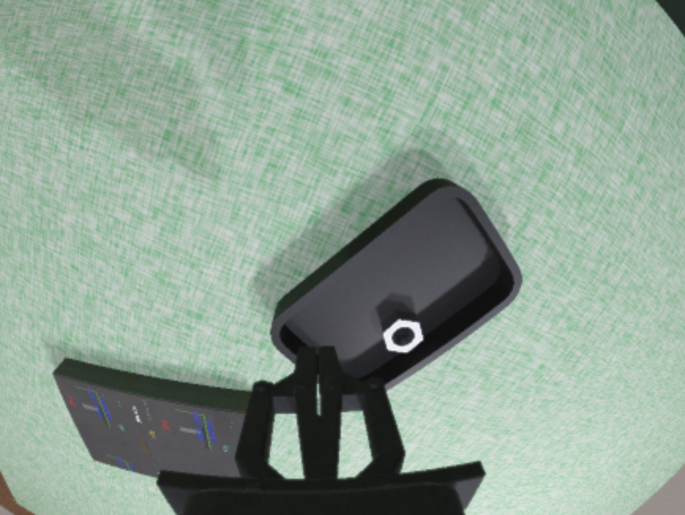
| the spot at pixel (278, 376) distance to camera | 27.6 cm |
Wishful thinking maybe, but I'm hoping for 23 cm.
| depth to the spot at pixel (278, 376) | 27.6 cm |
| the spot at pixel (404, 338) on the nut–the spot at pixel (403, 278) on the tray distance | 4.6 cm |
